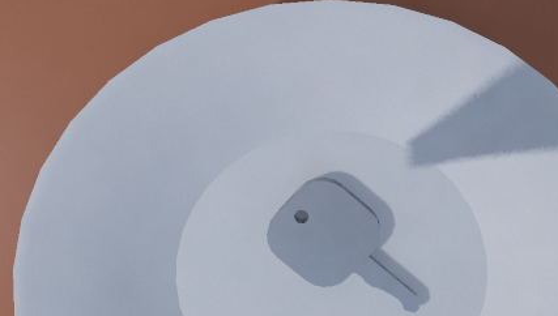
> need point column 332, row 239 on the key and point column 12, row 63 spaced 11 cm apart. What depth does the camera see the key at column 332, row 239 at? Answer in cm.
14.8
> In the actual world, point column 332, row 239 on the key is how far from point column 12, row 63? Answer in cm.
10.1
